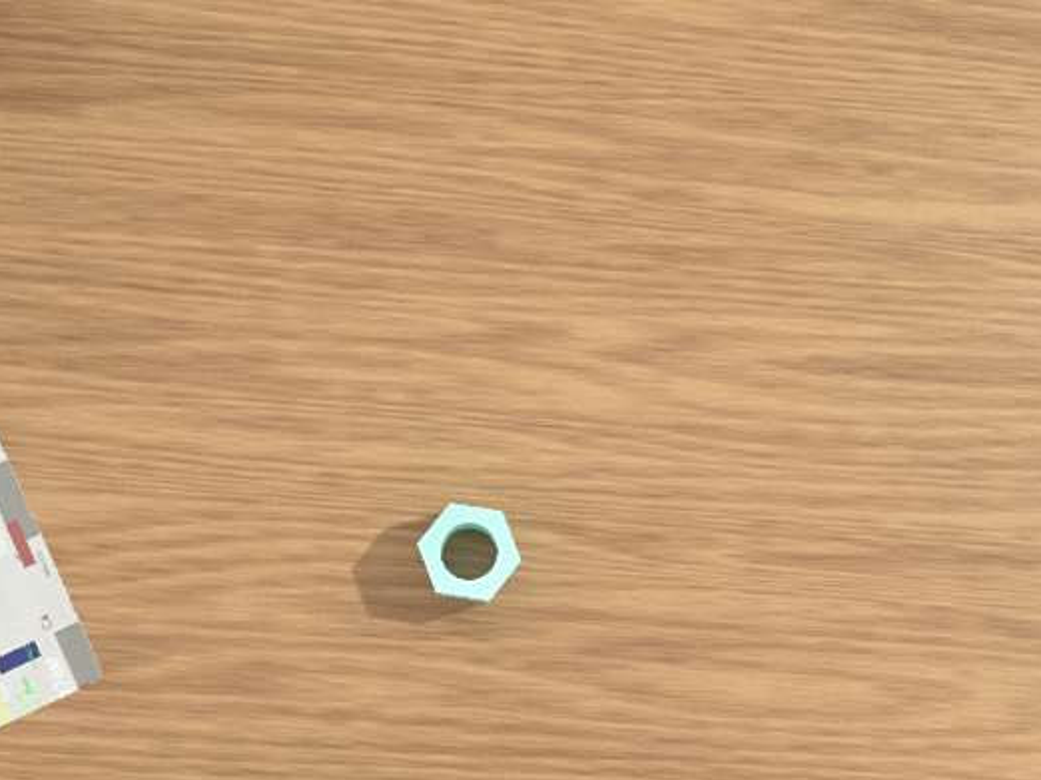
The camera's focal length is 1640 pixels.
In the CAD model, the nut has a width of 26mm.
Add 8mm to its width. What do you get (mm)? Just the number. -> 34
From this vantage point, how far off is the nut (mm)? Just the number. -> 478
